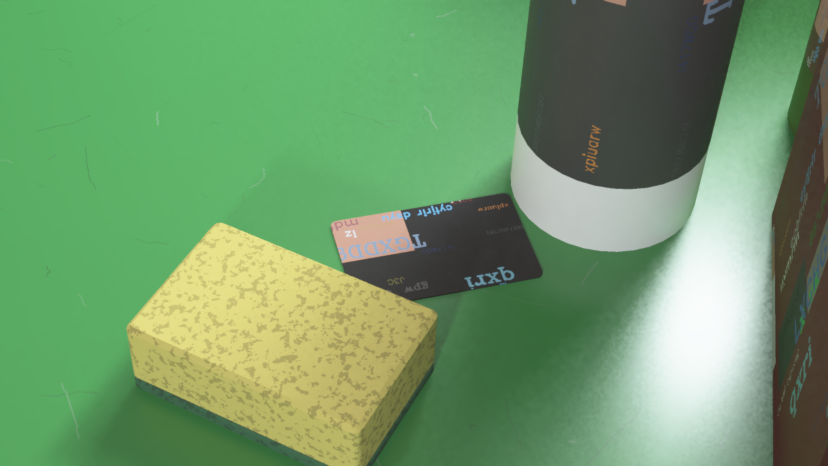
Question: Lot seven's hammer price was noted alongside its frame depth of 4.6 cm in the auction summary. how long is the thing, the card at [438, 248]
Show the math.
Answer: Distance ≈ 66.7 cm
Edges: (343, 266), (526, 235)
Size in pixels = √((526 - 343)² + (266 - 235)²) = 186 px
Focal length ≈ 1480 px
Physical size = distance × size in pixels / focal length = 66.7 × 186 / 1480 = 8.4 cm
